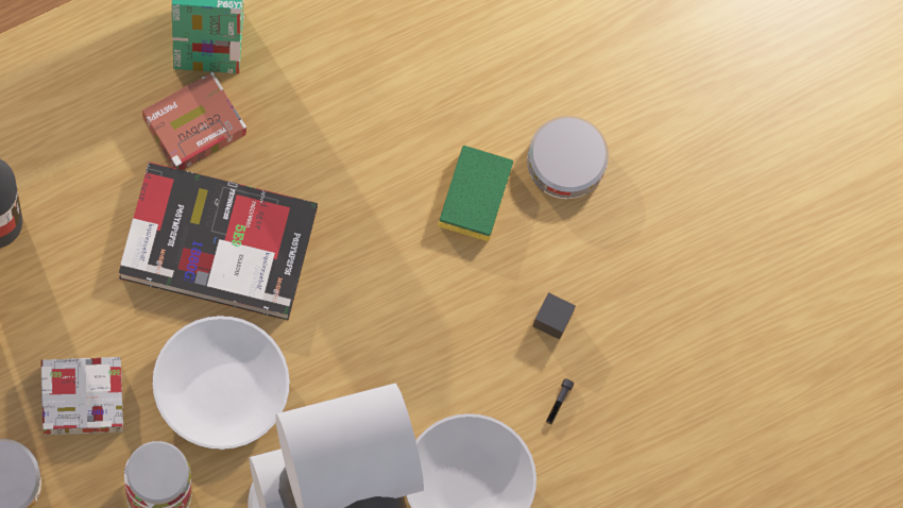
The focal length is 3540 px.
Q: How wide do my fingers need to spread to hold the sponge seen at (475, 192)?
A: 0.06m.
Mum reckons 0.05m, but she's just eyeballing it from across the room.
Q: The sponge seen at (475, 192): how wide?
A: 0.06m.
